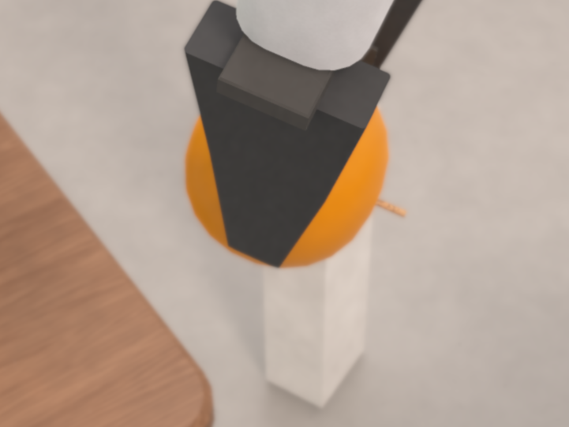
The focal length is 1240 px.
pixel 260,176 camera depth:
329 mm
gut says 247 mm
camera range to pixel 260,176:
329 mm
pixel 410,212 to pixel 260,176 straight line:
1210 mm
